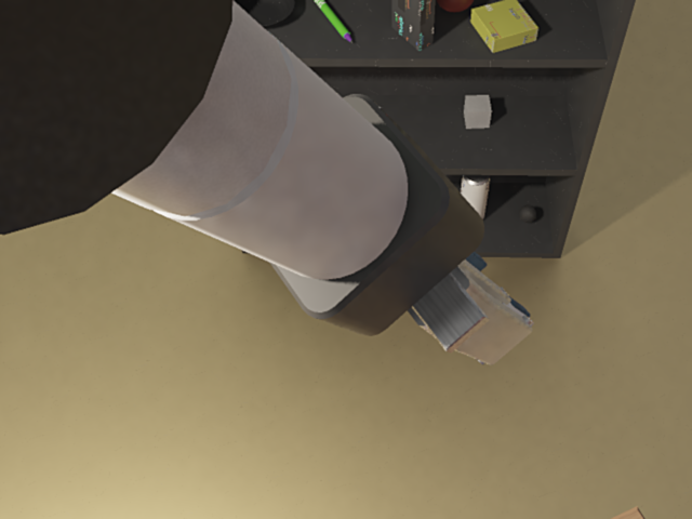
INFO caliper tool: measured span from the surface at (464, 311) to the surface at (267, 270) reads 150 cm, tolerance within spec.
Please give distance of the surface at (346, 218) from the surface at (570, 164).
138.9 cm
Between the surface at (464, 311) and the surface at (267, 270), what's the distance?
150 cm
